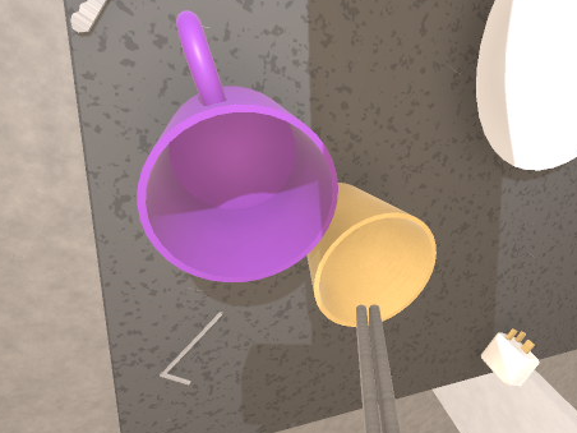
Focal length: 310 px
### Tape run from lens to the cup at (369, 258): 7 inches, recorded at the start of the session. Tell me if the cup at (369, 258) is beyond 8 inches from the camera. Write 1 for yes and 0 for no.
0

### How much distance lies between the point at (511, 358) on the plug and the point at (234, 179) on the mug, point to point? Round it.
Approximately 12 inches

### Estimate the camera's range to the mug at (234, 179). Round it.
Approximately 6 inches

